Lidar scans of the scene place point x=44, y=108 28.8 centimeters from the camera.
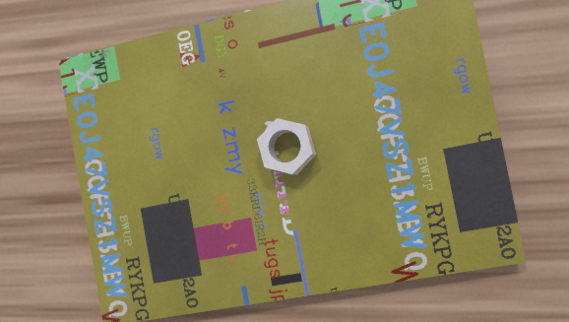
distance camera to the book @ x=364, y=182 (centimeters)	24.8
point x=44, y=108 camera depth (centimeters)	28.8
